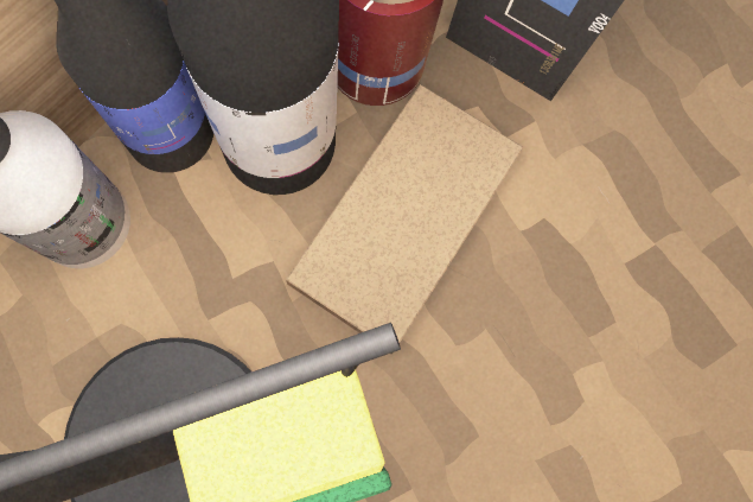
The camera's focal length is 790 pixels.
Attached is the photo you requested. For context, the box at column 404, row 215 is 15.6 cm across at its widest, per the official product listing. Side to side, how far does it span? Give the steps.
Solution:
Real size = 15.6 cm (as stated)
So the width is 15.6 cm.
